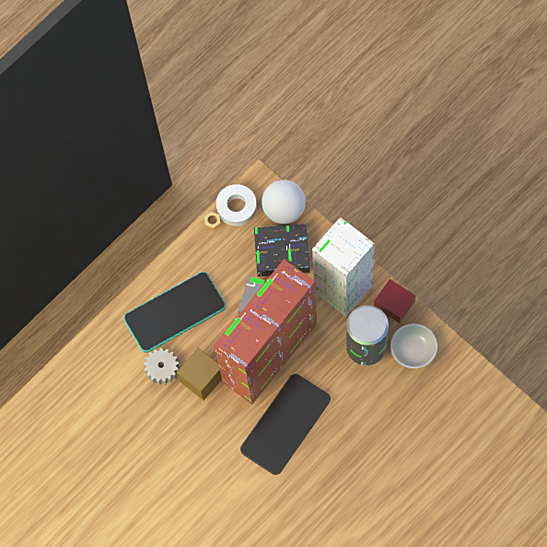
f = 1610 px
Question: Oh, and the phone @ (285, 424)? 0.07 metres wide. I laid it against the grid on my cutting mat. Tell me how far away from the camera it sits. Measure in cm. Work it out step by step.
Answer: Real span = 7.0 cm (given)
Edge pixels: (266, 411), (304, 437)
Span in the image = √((304 − 266)² + (437 − 411)²) = 46 px
Depth = focal length × real span ÷ span in the image = 1610 × 7.0 ÷ 46 = 245.0 cm
